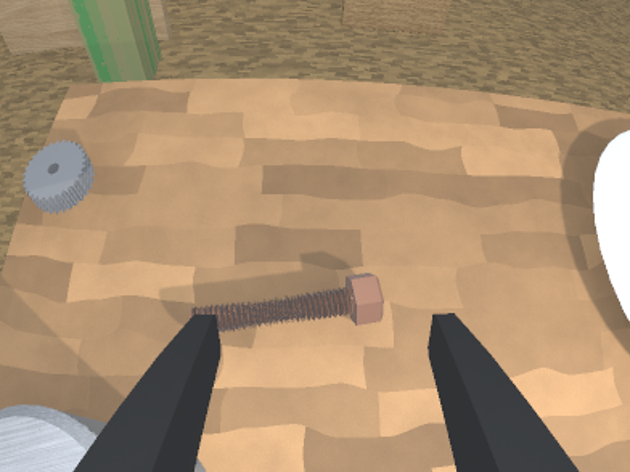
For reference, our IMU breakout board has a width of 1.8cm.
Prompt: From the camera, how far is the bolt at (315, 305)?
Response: 23cm, roughly.

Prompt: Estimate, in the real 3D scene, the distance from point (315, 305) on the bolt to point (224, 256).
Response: Straight line: 7cm.

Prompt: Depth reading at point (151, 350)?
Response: Estimated at 23cm.

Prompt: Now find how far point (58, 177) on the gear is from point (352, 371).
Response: Roughly 22cm.

